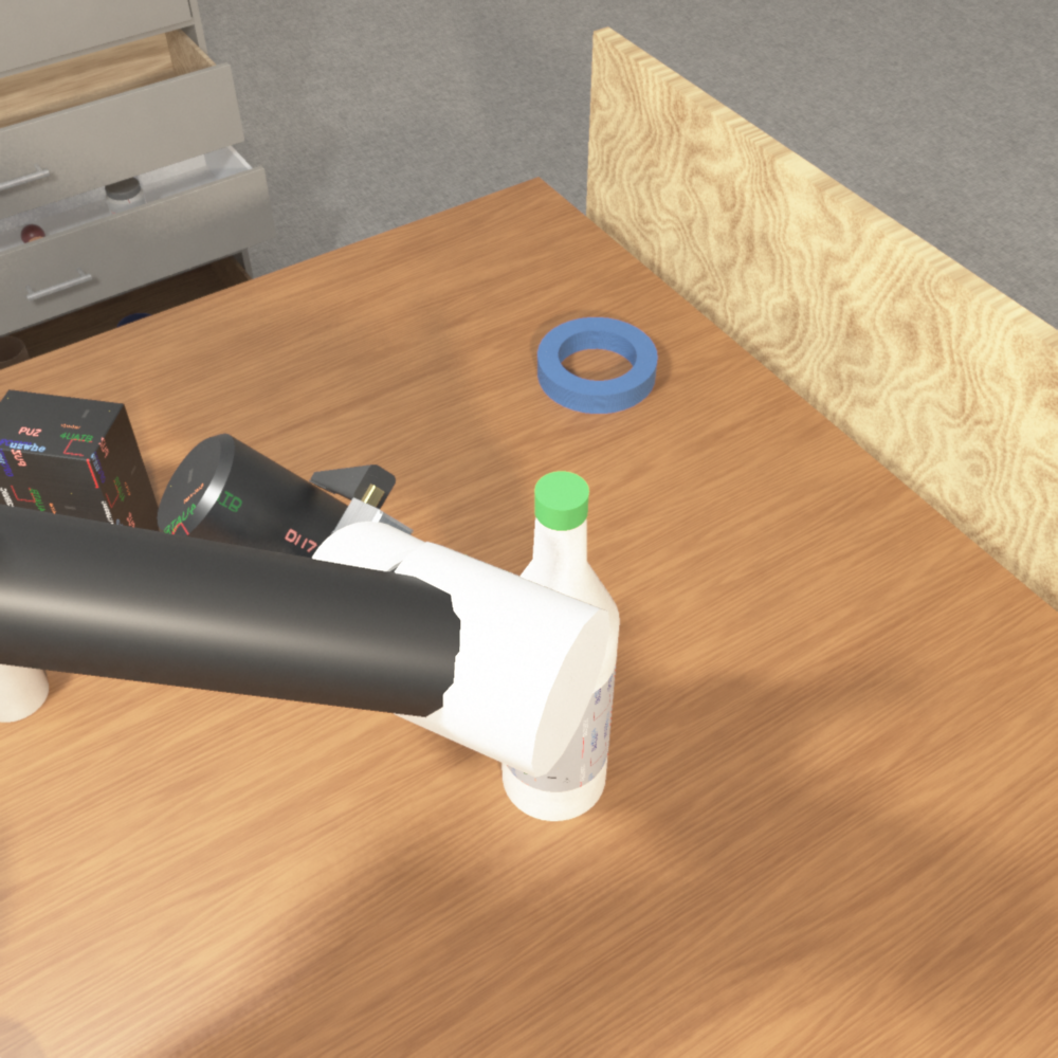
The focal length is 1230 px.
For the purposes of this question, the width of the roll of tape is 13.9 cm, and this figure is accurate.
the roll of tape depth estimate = 140.8 cm
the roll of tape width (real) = 13.9 cm
